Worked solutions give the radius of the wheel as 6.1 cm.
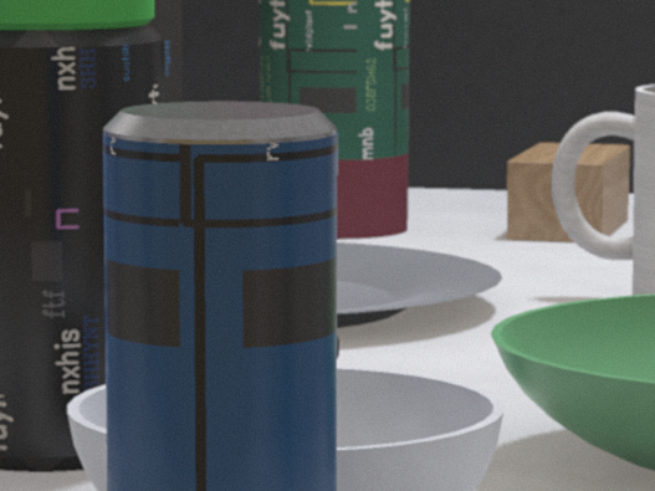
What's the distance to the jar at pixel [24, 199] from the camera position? 85.6 cm
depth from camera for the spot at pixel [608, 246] 120.7 cm
